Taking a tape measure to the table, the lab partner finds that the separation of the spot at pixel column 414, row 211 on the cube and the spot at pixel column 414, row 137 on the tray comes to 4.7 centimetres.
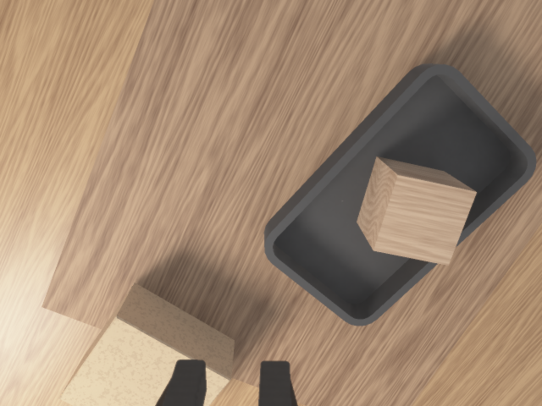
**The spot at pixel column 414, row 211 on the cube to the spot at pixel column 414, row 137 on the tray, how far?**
4.7 centimetres

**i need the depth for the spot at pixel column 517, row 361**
27.9 centimetres

